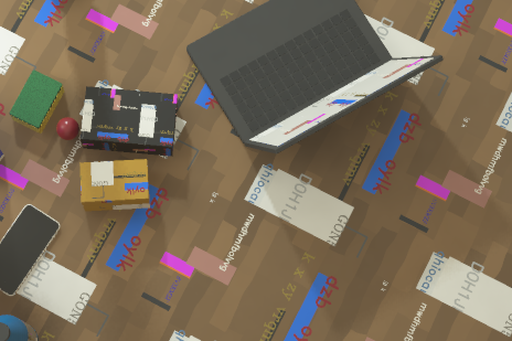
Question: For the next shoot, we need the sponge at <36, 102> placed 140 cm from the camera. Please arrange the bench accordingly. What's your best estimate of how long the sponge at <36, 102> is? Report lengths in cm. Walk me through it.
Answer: Distance ~ 168.2 cm
Edge pixels: (24, 124), (50, 77)
Size in the image = sqrt((50 - 24)**2 + (124 - 77)**2) = 54 px
Focal length ~ 970 px
Actual size = distance * size in the image / focal length = 168.2 * 54 / 970 = 9.4 cm
